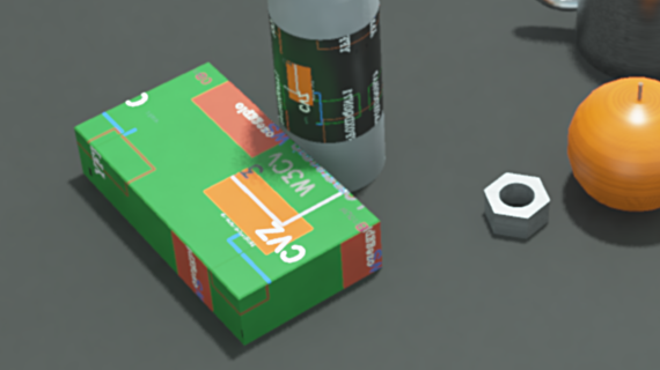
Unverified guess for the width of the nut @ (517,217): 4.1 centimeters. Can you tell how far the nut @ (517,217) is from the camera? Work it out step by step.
Actual size: about 3.5 cm
Edge pixels: (484, 203), (548, 208)
Apparent size = sqrt((548 - 484)^2 + (208 - 203)^2) = 64 px
Focal length: about 1790 px
Depth = focal length * actual size / apparent size = 1790 * 3.5 / 64 = 97.9 cm
